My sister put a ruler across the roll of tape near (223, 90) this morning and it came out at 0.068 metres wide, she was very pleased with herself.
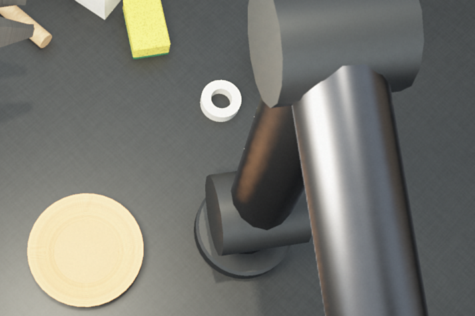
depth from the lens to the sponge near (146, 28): 1.399 metres.
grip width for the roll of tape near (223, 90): 0.068 metres.
